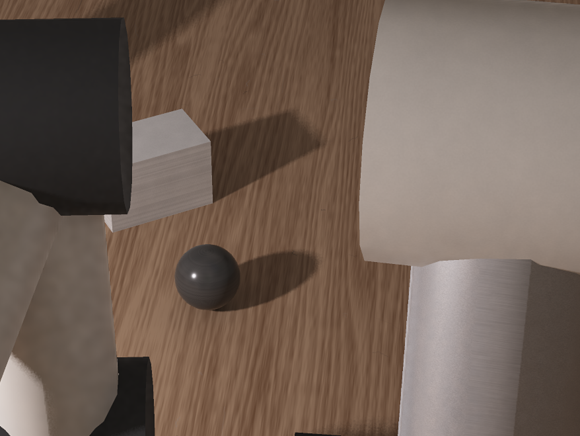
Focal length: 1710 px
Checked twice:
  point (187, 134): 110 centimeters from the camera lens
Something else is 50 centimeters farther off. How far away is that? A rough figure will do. 160 centimeters
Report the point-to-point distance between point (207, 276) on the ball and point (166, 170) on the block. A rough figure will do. roughly 11 centimeters
